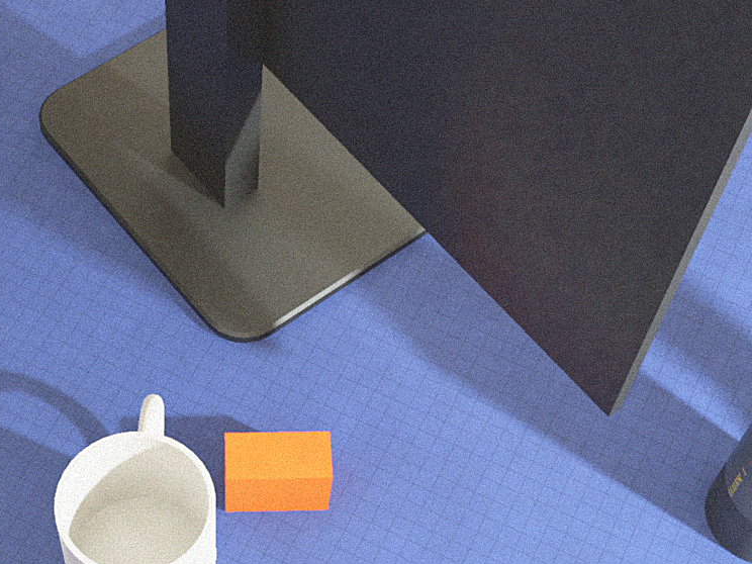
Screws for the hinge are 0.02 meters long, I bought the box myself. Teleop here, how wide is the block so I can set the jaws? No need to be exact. Roughly 0.06 meters.
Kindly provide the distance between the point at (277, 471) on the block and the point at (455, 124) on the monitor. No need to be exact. Roughly 0.21 meters.
